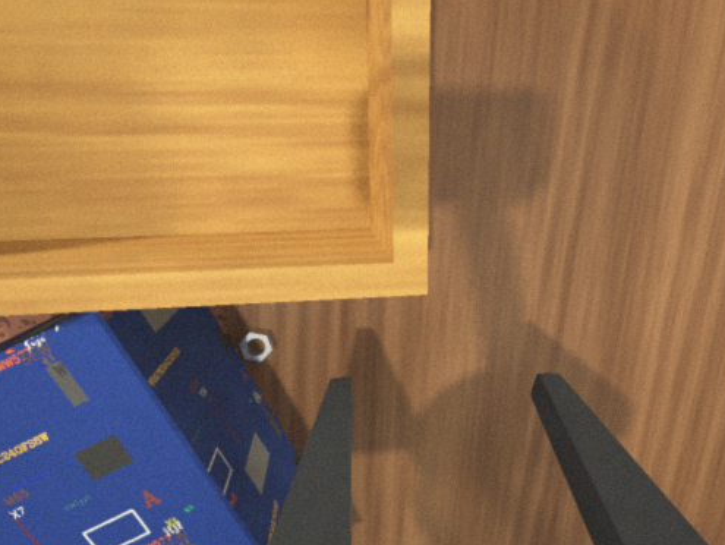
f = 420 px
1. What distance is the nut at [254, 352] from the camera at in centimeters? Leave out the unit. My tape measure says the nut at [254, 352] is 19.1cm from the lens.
19.1
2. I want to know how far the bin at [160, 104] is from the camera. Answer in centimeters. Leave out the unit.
16
